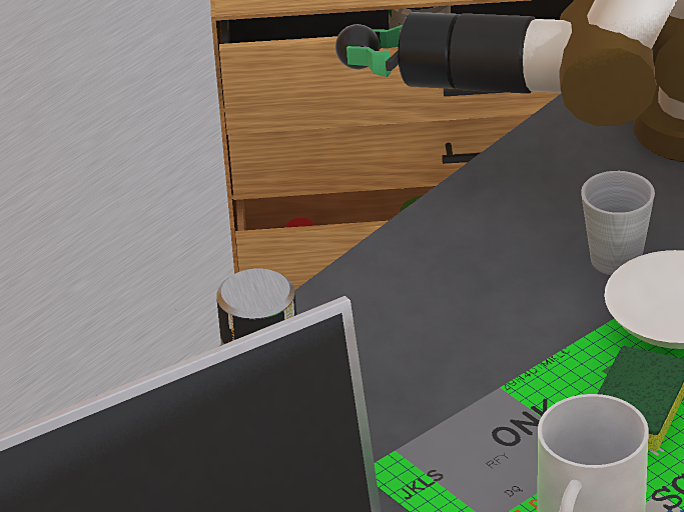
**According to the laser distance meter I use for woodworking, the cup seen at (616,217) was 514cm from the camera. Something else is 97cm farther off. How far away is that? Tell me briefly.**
That comes to 611cm.

